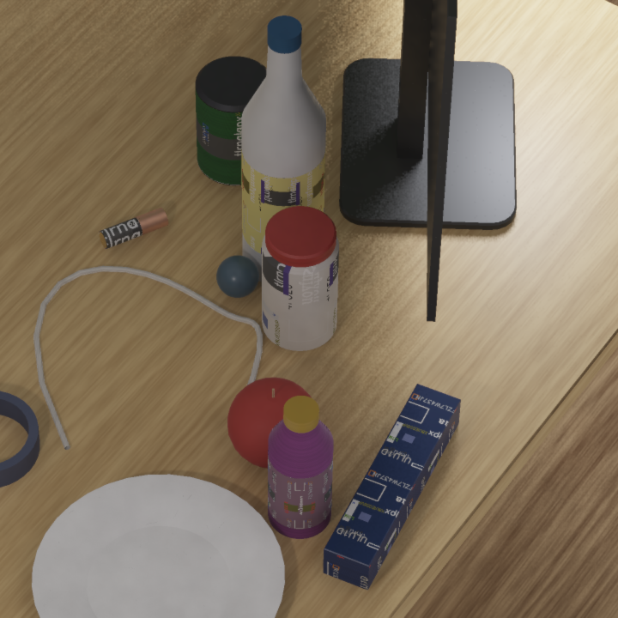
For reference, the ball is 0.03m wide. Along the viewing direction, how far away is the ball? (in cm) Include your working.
Physical size ≈ 3.0 cm (your figure)
Endpoints: (216, 276), (258, 276)
Size in pixels = 258 - 216 = 42 px
Focal length ≈ 2900 px
Depth = focal length × physical size / size in pixels = 2900 × 3.0 / 42 = 207.1 cm
